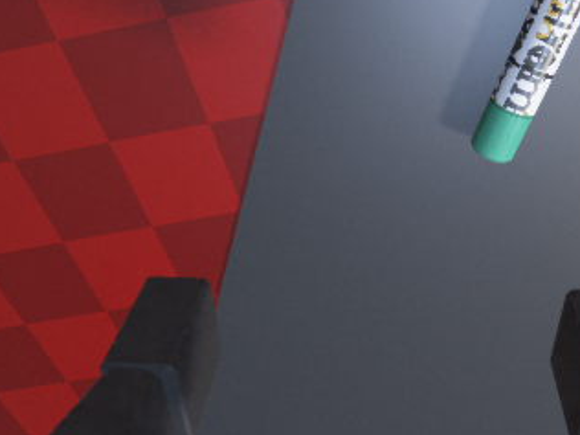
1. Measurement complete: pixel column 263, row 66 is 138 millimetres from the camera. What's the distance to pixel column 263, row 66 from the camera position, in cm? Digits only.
13.8
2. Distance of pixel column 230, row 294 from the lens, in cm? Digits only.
17.4
